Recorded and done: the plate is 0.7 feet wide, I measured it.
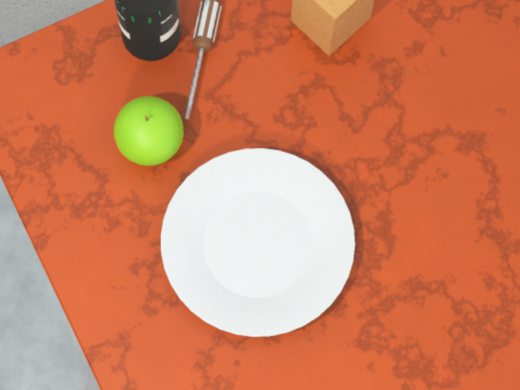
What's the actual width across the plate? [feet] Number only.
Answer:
0.7
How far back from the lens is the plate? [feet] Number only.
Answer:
5
